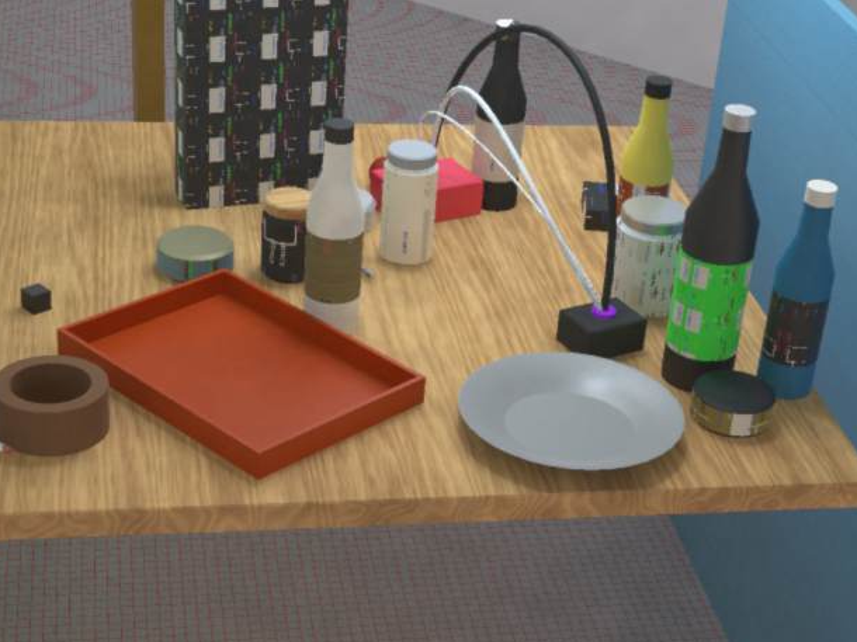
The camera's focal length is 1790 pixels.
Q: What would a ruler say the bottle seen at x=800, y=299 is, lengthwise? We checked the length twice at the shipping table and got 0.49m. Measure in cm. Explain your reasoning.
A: Physical size = 49.0 cm, as given
There's nothing to calculate: the length is 49.0 cm.
